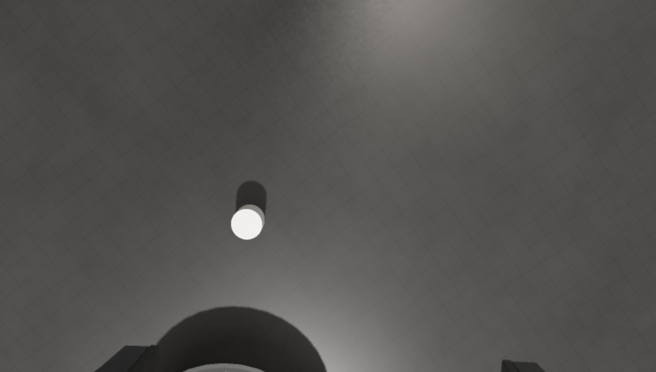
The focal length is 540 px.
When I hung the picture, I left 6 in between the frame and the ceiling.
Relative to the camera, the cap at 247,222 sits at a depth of 15 in.
